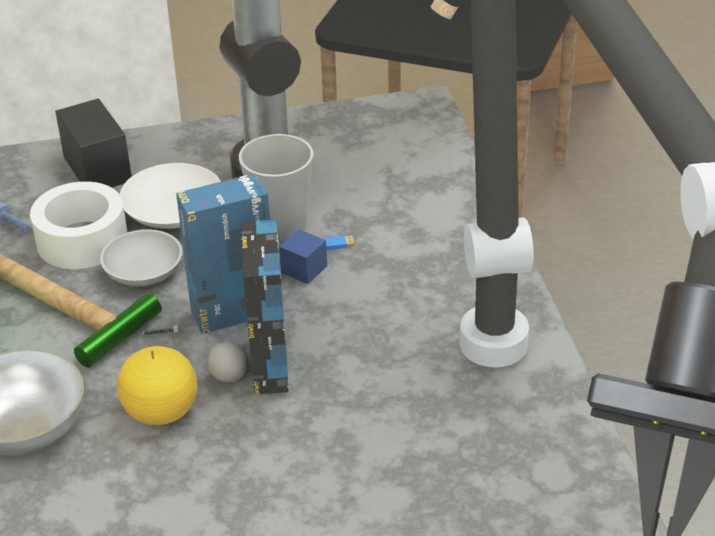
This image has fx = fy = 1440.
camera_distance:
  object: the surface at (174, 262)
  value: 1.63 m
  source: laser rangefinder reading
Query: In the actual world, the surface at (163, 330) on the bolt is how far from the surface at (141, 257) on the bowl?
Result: I get 0.13 m.
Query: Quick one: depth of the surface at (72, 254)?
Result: The camera is 1.63 m from the surface at (72, 254).
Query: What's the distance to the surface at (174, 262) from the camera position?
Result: From what you told me, 1.63 m.
